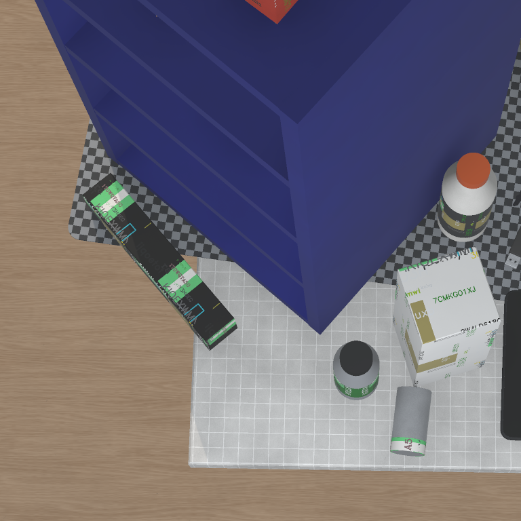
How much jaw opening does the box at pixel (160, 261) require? Around 4 centimeters.
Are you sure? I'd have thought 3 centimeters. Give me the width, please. Around 4 centimeters.
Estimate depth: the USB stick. Around 155 centimeters.
